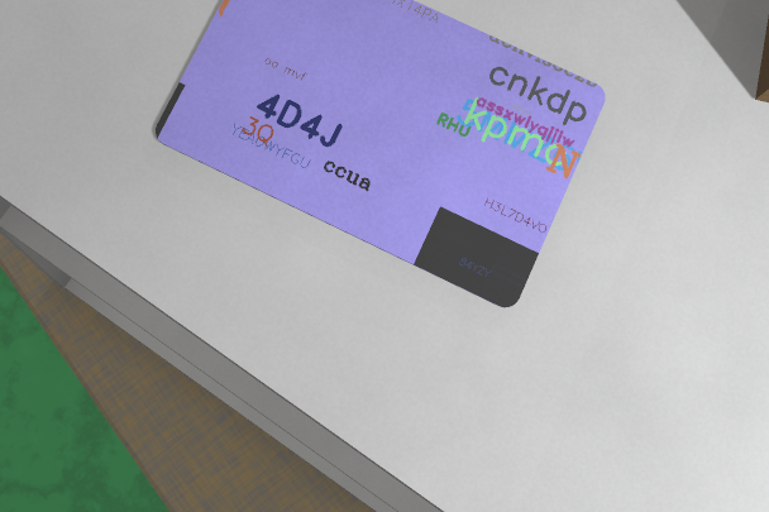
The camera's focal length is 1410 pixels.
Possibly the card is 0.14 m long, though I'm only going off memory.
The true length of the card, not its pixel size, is 0.086 m.
